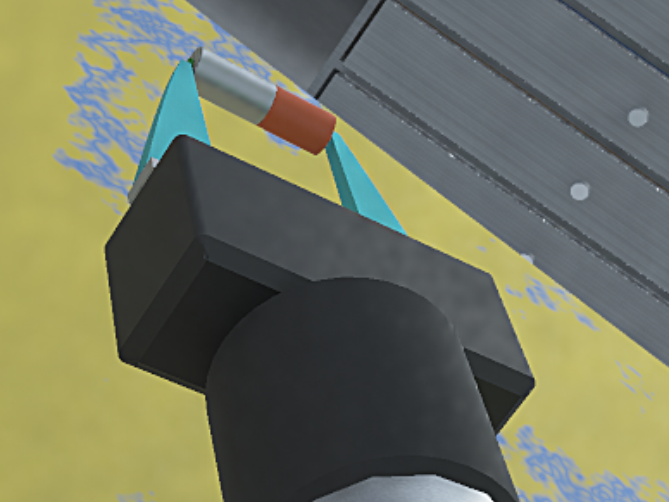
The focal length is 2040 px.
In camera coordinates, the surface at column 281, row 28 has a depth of 137 inches.
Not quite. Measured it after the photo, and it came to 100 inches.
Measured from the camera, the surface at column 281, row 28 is 100 inches away.
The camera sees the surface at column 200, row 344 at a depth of 15 inches.
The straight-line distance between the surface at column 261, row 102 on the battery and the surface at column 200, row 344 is 4 inches.
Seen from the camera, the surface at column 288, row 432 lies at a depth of 13 inches.
